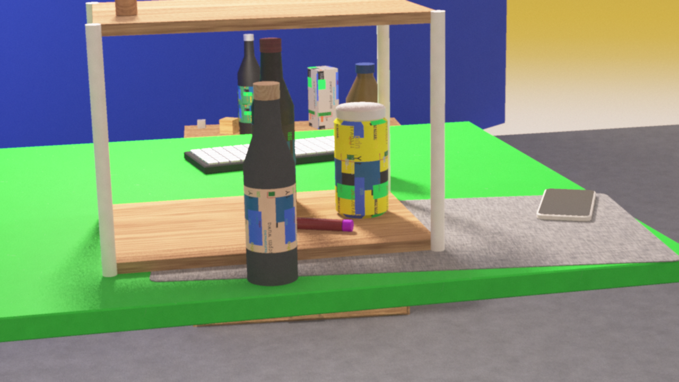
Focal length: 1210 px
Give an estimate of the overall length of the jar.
0.15 m
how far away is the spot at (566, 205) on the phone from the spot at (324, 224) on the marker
0.36 m
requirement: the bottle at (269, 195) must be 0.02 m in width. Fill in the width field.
0.06 m
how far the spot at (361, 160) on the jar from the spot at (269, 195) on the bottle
0.26 m
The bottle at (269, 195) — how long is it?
0.23 m
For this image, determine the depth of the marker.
1.56 m
